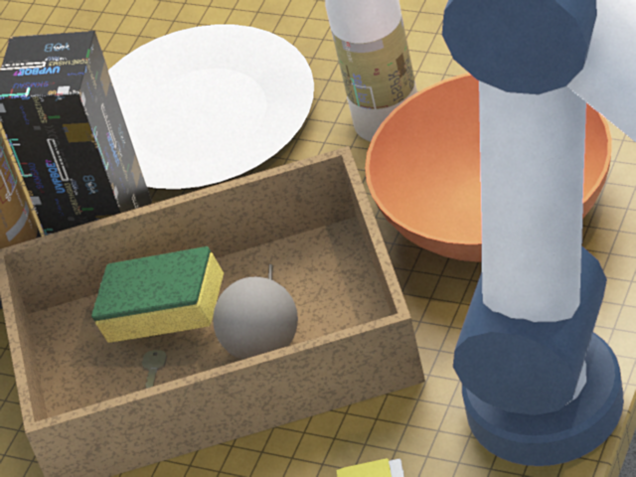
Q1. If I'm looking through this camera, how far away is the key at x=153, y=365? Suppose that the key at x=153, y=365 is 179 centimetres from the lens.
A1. The distance between the lens and the key at x=153, y=365 is 179 centimetres.

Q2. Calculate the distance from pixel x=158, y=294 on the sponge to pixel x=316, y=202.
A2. Measured point to point, pixel x=158, y=294 on the sponge and pixel x=316, y=202 are 17 centimetres apart.

